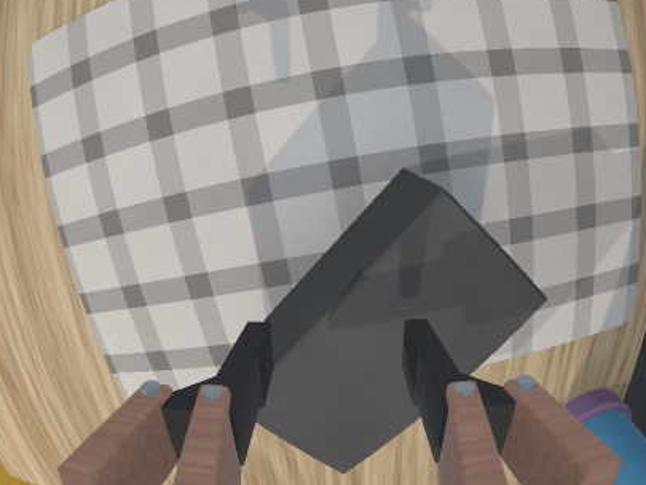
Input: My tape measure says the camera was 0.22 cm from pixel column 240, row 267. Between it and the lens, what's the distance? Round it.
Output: It looks closer to 0.22 meters, so I'd double-check that 0.22 cm.
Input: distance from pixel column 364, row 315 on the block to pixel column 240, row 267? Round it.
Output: Just about 0.11 meters.
